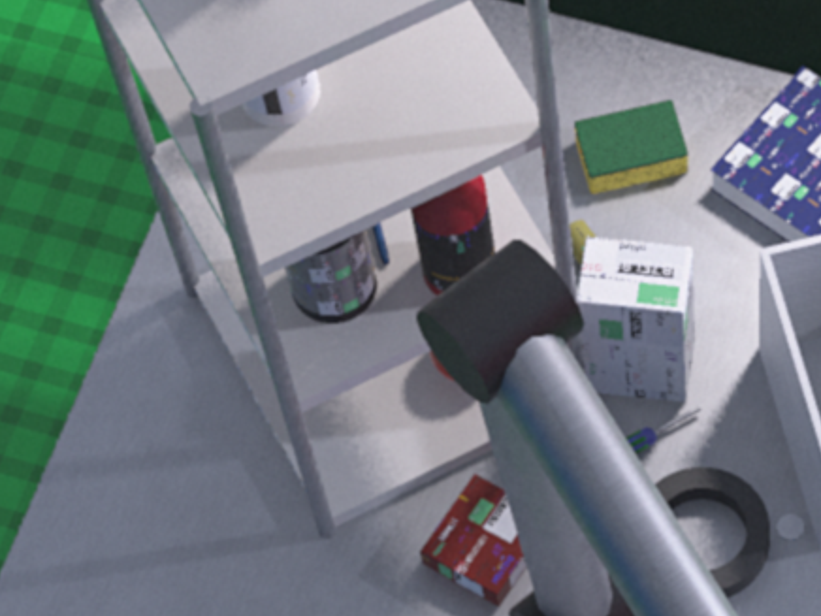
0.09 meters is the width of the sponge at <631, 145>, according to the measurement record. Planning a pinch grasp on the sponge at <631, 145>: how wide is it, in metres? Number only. 0.09
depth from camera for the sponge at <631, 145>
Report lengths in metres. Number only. 2.61
